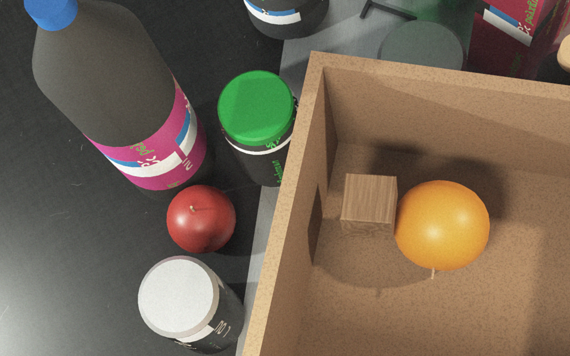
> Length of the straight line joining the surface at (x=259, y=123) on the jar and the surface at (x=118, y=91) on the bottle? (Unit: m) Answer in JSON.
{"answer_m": 0.139}
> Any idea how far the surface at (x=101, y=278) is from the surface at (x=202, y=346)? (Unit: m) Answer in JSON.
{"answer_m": 0.15}
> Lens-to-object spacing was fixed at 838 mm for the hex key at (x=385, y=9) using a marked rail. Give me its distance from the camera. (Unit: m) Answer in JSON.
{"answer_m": 0.838}
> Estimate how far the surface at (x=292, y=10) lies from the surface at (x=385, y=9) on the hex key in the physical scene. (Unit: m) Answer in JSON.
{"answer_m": 0.107}
